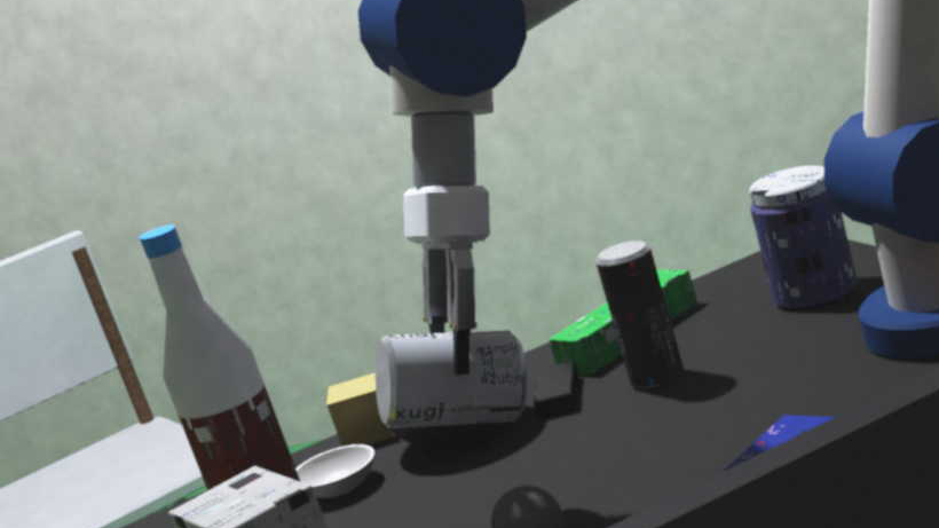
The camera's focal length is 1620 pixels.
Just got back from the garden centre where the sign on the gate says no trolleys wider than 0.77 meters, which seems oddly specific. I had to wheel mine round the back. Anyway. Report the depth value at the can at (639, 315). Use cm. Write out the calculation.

Actual size: about 14.0 cm
Edge pixels: (620, 244), (661, 388)
Size in pixels = sqrt((661 - 620)^2 + (388 - 244)^2) = 150 px
Depth = focal length * actual size / size in pixels = 1620 * 14.0 / 150 = 151.2 cm
